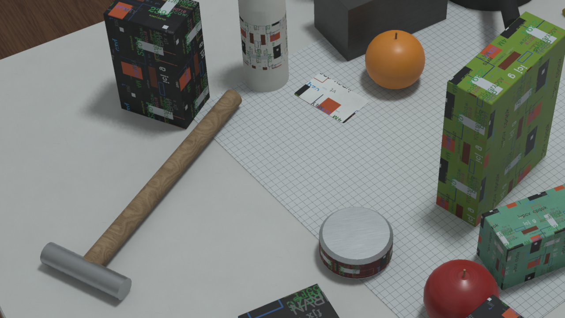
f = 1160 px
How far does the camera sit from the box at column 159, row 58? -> 4.7 ft
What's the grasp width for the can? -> 0.3 ft
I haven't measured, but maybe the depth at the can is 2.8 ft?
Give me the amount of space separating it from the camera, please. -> 4.3 ft
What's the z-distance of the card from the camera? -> 5 ft
